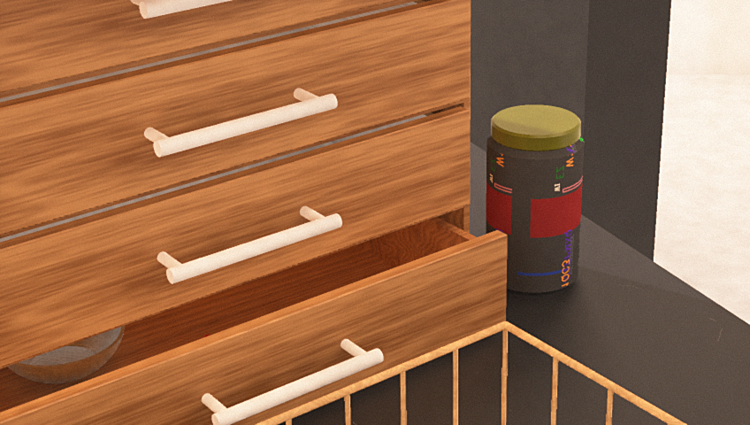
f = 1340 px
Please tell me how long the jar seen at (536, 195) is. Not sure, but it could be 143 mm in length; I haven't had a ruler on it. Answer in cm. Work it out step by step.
Distance ≈ 117.1 cm
Edge pixels: (533, 295), (535, 104)
Size in the image = √((535 − 533)² + (295 − 104)²) = 191 px
Actual size = distance × size in the image / focal length = 117.1 × 191 / 1340 = 16.7 cm
